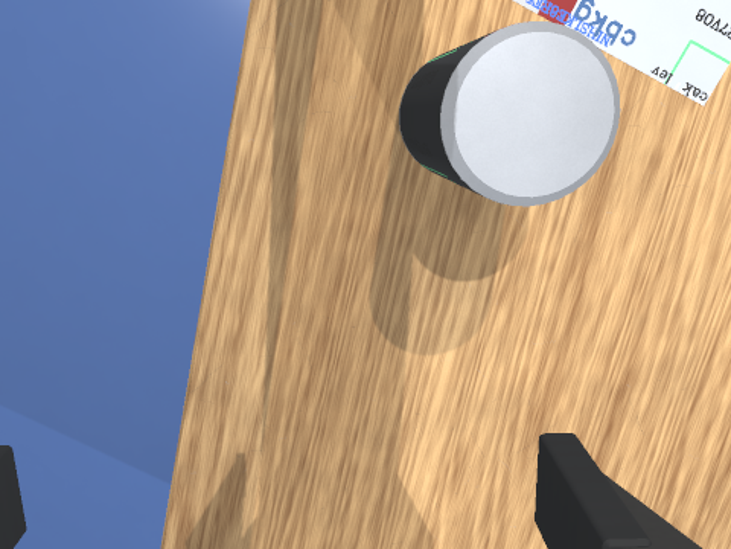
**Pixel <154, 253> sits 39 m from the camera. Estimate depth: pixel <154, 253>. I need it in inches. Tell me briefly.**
About 39 inches, going by the photo. Is 39 m a typo?

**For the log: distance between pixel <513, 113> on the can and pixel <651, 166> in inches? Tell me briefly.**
That's roughly 6.7 inches.

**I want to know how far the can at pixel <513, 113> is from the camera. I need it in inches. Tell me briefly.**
Looks like 9.5 inches.

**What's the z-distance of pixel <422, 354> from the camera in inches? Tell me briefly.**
It's about 15.4 inches away.

